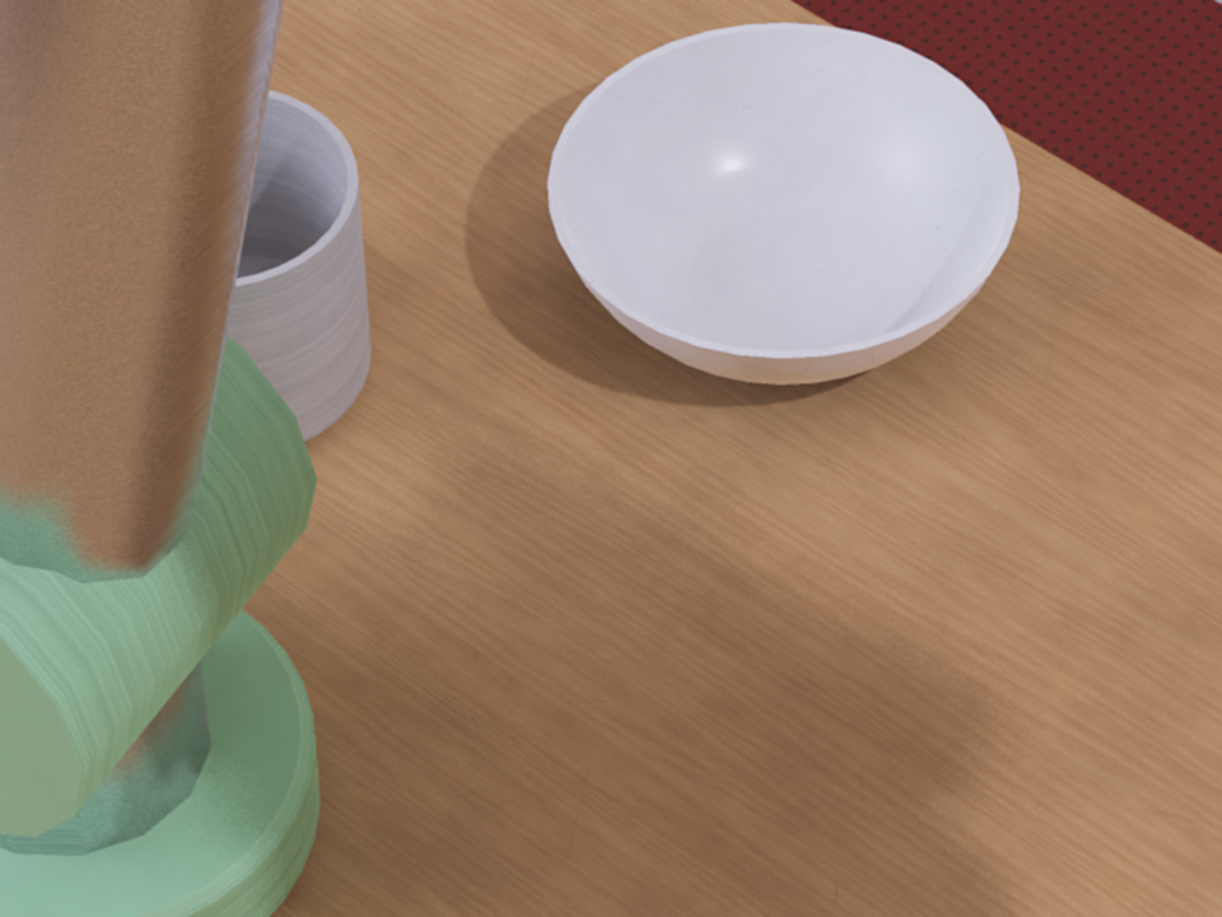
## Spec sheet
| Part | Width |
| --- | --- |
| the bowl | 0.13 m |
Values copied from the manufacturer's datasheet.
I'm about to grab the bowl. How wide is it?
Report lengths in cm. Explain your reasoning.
Actual span ≈ 13.0 cm (from the question)
Answer: 13.0 cm
